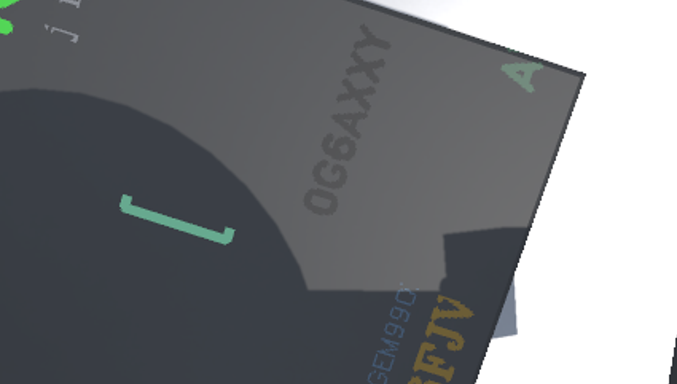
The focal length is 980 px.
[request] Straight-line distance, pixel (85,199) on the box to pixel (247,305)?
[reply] 2.5 centimeters
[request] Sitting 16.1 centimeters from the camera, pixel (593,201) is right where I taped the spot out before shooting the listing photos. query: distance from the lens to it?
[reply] 16.1 centimeters
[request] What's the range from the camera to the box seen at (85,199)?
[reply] 12.2 centimeters
